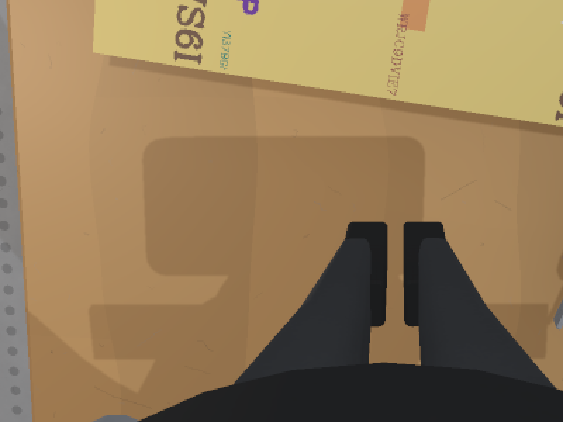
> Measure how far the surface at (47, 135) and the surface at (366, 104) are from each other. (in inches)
approx. 4.1 inches
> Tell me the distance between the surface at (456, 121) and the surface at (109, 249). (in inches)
approx. 4.9 inches
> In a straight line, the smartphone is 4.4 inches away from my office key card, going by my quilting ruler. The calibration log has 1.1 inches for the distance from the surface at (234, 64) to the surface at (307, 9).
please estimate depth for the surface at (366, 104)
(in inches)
approx. 10.5 inches
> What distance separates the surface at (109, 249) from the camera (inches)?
approx. 11.7 inches
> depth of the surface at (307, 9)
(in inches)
approx. 9.1 inches
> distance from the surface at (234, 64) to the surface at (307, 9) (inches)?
1.1 inches
